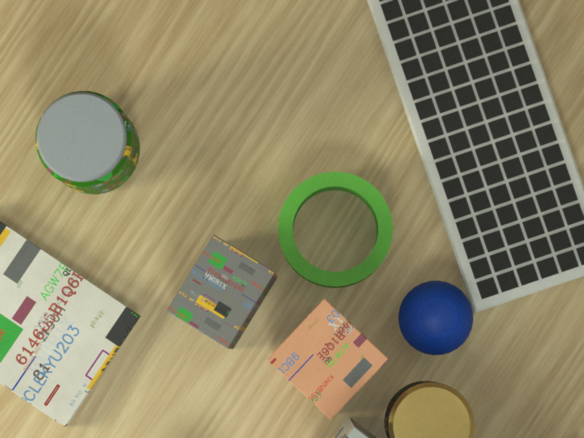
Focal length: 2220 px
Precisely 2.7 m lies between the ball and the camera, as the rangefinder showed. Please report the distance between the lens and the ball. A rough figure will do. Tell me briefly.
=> According to the information above, 2.7 m.
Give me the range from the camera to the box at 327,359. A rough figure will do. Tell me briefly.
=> 2.5 m from the camera.
